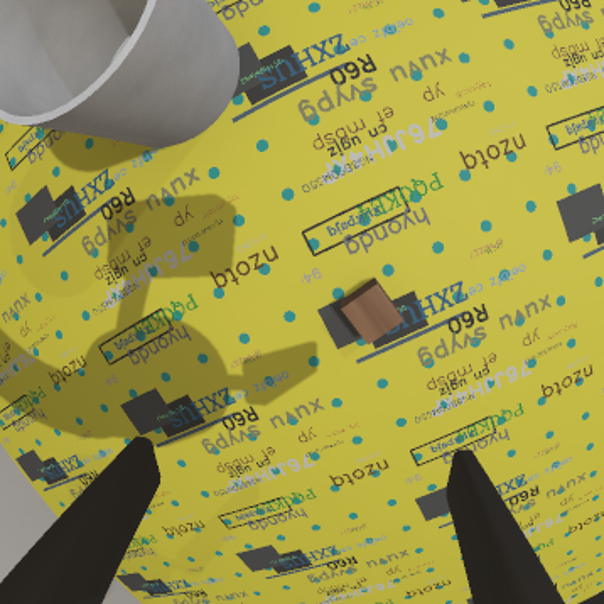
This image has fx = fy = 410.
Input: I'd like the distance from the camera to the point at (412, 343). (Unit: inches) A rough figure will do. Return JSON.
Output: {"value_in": 9}
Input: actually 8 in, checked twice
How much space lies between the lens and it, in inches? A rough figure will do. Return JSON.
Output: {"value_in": 8}
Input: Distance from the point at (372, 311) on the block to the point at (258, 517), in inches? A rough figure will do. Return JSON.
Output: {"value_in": 6}
